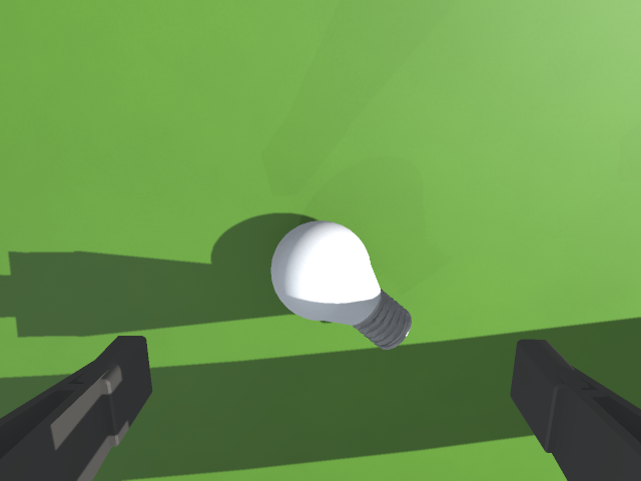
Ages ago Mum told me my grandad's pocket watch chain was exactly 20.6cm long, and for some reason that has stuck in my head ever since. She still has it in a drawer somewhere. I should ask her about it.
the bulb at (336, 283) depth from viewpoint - 13.2cm
